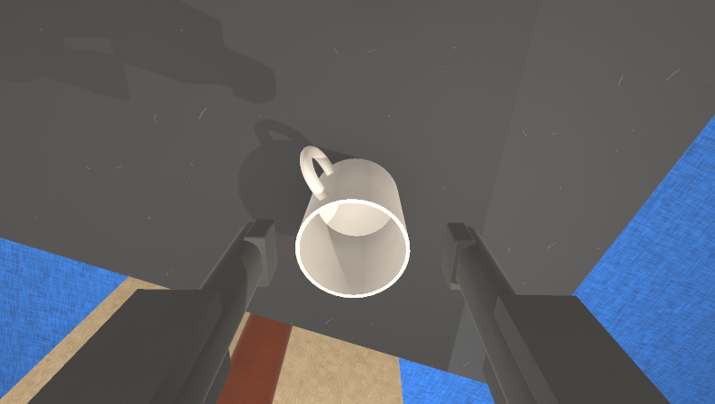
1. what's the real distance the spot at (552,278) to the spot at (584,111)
around 19.7 cm
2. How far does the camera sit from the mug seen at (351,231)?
around 38.8 cm
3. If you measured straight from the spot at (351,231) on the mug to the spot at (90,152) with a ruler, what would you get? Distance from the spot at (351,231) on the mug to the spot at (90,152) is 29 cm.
29 cm
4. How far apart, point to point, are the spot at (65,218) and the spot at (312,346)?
around 60.4 cm
